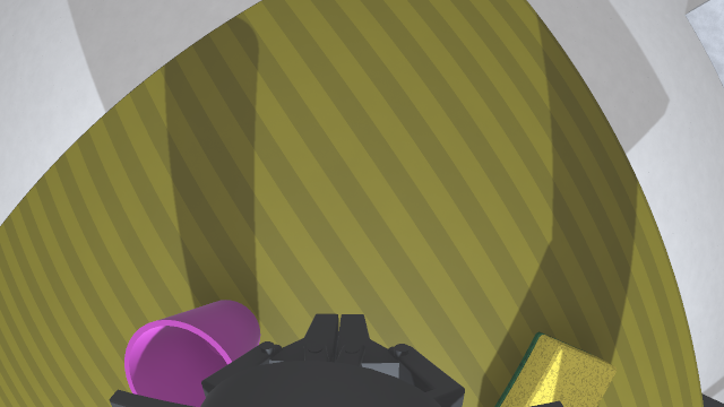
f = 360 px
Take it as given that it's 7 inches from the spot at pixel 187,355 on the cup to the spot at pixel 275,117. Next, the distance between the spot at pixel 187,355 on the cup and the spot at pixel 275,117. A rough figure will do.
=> 7 inches.
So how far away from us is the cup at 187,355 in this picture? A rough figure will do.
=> Around 8 inches.
